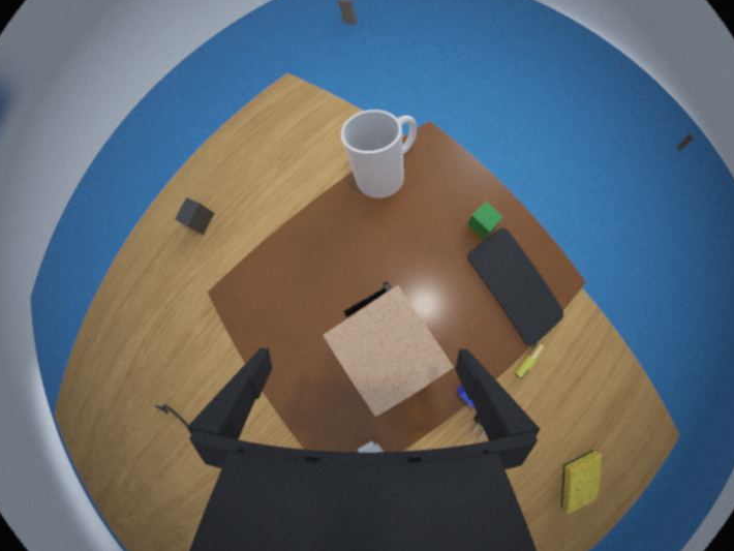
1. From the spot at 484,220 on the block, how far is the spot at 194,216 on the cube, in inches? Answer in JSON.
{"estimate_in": 17}
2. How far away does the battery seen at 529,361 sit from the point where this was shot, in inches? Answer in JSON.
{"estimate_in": 11.3}
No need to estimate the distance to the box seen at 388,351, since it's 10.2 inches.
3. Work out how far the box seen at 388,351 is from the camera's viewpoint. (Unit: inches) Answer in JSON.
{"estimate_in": 10.2}
